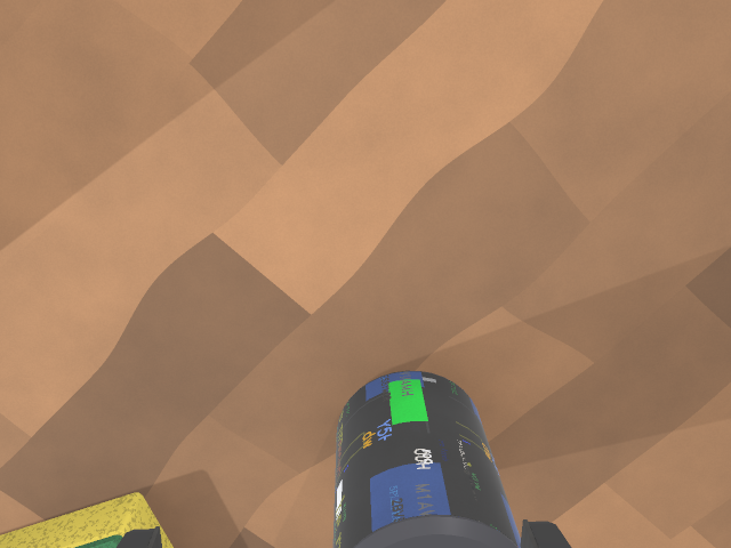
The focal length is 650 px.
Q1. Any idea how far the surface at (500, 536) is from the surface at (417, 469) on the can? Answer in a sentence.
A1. A straight line from the surface at (417, 469) on the can to the surface at (500, 536) would be 38 mm long.

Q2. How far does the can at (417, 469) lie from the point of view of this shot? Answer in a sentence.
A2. Measured from the camera, the can at (417, 469) is 247 mm away.

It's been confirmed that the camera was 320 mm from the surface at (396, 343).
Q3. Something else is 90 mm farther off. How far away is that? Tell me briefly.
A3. That would be 410 mm.

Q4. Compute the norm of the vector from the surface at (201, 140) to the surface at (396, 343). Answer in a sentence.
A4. The vector from the surface at (201, 140) to the surface at (396, 343) has a length of 133 mm.

